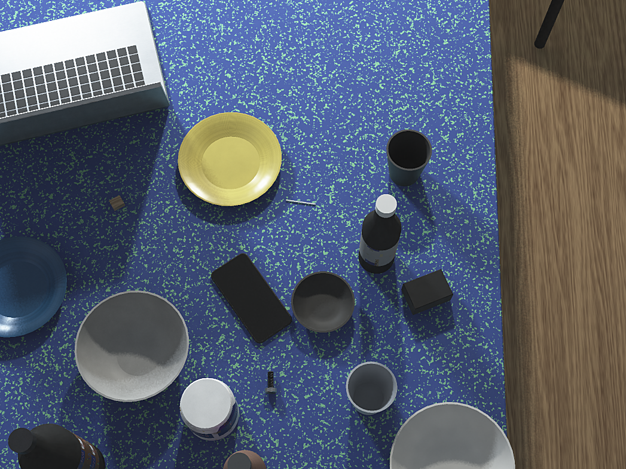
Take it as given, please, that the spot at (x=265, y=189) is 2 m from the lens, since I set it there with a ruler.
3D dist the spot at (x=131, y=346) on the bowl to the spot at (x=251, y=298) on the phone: 0.27 m.
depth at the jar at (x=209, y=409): 1.73 m.
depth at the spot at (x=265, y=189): 2 m.
